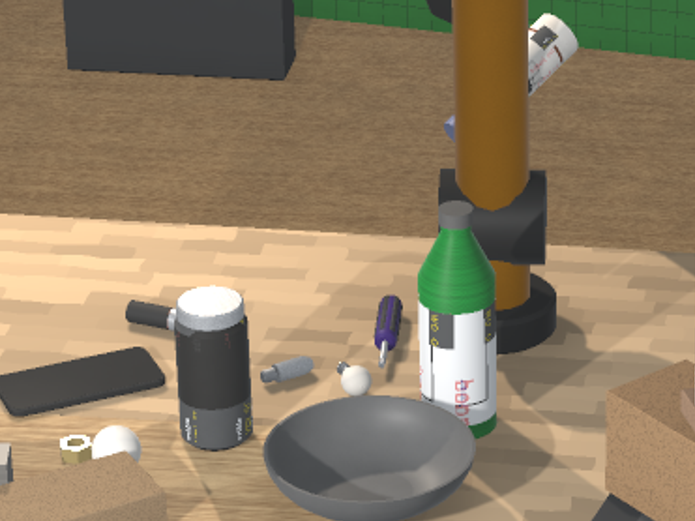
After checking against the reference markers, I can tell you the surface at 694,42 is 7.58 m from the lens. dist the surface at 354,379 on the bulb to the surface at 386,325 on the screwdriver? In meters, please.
0.14
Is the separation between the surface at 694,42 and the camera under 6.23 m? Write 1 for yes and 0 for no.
0
